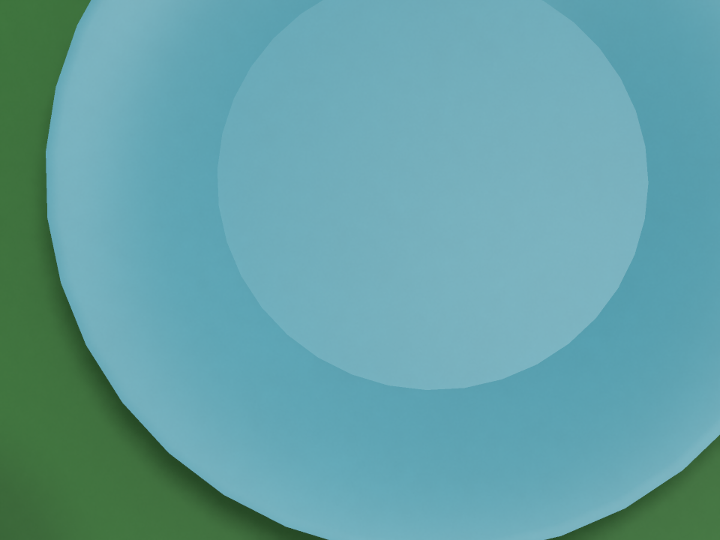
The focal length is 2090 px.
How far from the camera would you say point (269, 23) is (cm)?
51.5 centimeters.
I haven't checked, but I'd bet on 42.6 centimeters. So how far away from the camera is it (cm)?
51.5 centimeters.
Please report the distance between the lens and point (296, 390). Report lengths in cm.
49.5 centimeters.
